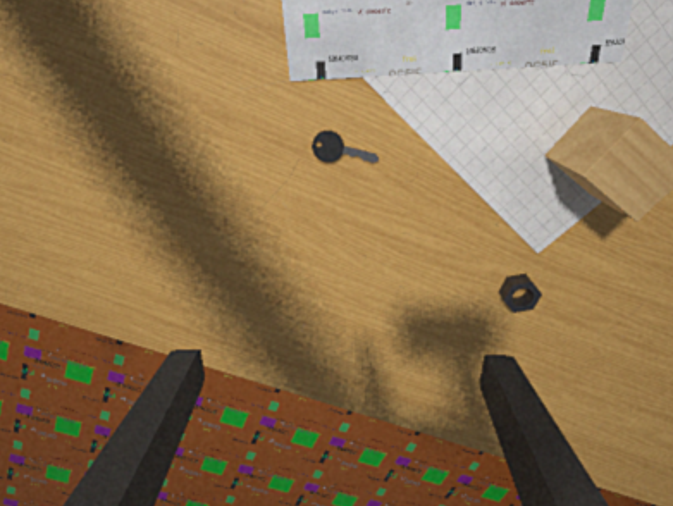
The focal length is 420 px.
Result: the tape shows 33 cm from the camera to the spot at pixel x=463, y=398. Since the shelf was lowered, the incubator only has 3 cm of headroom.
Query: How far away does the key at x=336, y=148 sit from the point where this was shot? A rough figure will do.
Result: 24 cm
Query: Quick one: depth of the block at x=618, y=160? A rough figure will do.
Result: 20 cm
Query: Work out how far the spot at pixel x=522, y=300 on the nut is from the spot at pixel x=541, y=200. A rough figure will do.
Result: 7 cm
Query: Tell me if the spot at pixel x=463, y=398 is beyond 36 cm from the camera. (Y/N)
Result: N
